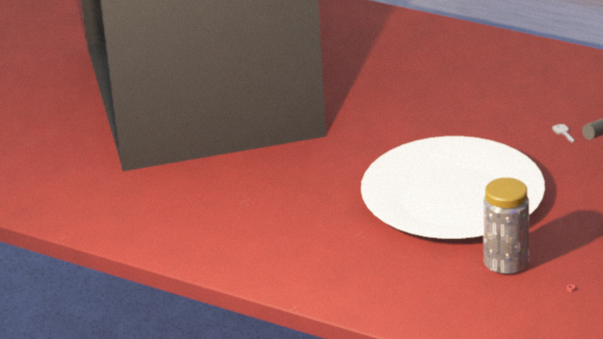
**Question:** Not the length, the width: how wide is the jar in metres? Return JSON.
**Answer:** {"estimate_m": 0.06}

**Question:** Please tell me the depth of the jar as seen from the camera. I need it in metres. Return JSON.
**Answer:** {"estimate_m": 2.49}

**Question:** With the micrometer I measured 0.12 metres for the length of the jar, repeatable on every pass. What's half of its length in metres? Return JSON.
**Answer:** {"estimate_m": 0.06}

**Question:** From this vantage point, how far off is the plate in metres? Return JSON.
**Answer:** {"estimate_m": 2.5}

